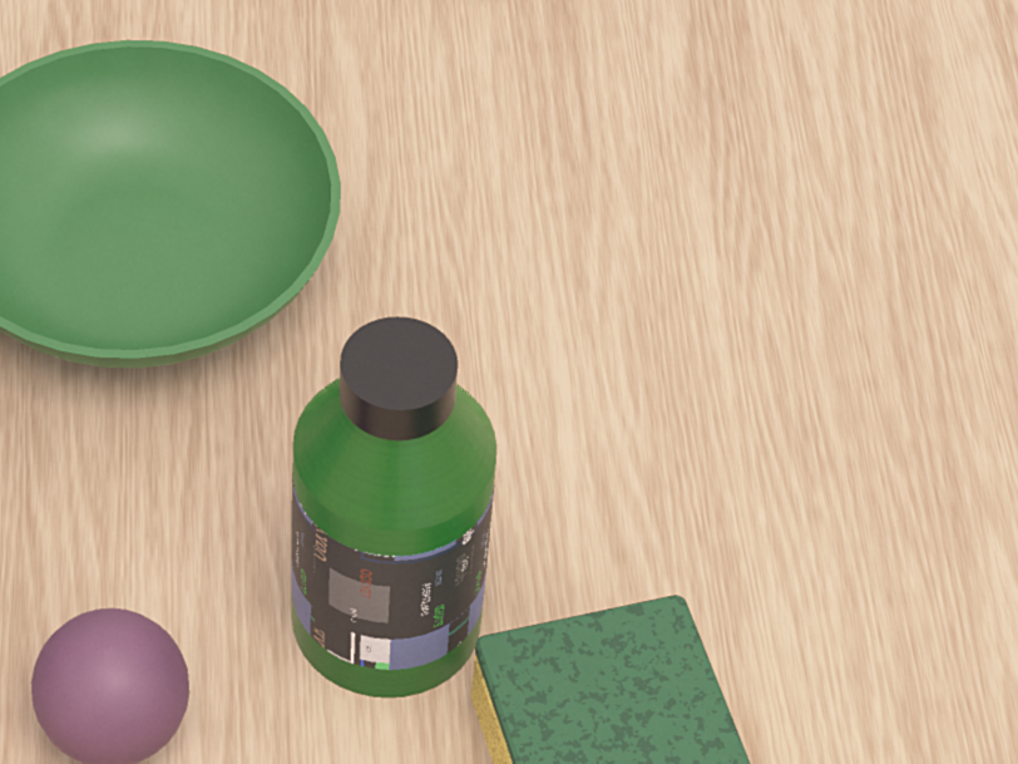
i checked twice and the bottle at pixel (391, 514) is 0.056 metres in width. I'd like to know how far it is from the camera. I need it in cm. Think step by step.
Real size = 5.6 cm (given)
Endpoints: (292, 500), (491, 514)
Size in the image = sqrt((491 - 292)^2 + (514 - 500)^2) = 199 px
Focal length: about 3070 px
Distance = focal length * real size / size in the image = 3070 * 5.6 / 199 = 86.4 cm
